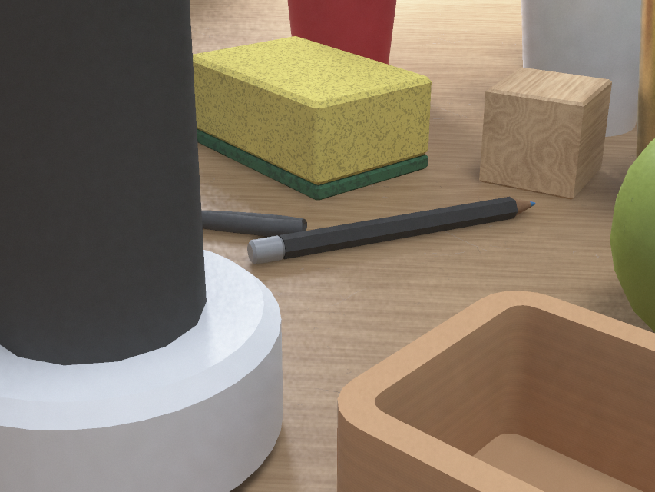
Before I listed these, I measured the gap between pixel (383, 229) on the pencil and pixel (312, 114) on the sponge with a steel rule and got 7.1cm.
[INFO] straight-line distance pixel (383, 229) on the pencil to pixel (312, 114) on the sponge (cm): 7.1
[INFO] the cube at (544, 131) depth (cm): 48.4
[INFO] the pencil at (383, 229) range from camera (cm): 44
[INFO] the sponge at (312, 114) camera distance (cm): 47.1
